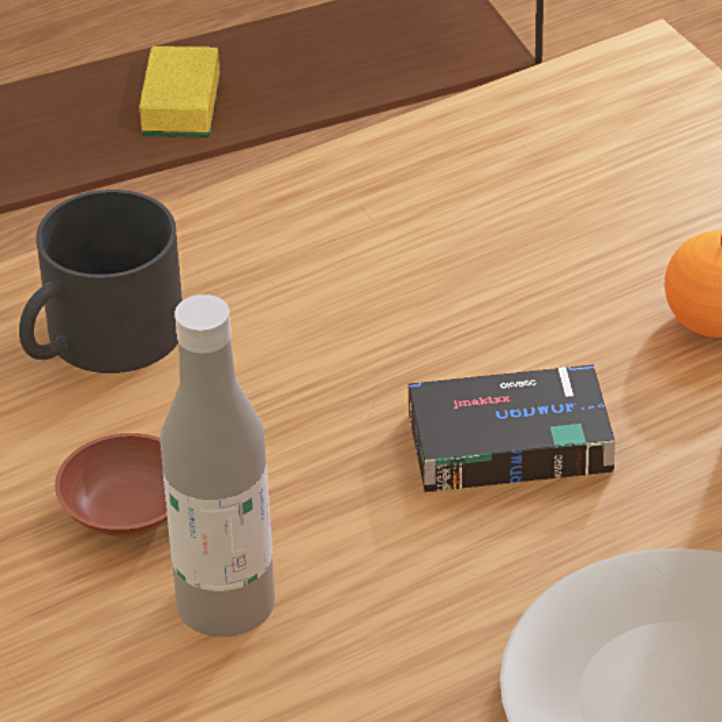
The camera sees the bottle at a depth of 161 centimeters.
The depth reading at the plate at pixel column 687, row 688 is 166 centimeters.
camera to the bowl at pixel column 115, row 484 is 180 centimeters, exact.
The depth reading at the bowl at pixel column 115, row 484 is 180 centimeters.
